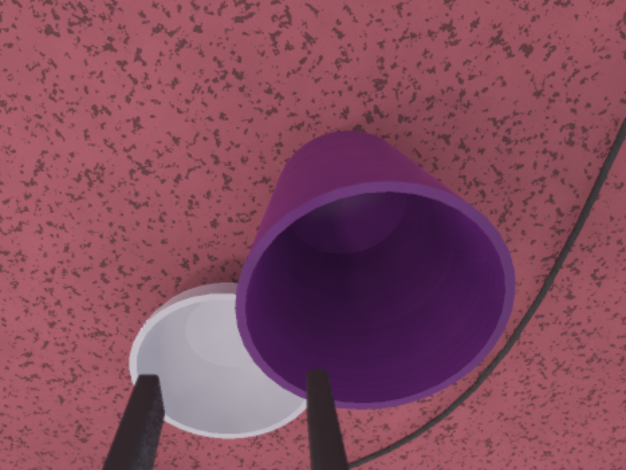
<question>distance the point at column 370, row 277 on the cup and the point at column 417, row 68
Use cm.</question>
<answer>8.5</answer>
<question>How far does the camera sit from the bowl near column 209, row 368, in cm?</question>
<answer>26.8</answer>
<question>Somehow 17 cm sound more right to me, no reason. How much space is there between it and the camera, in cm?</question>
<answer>26.8</answer>
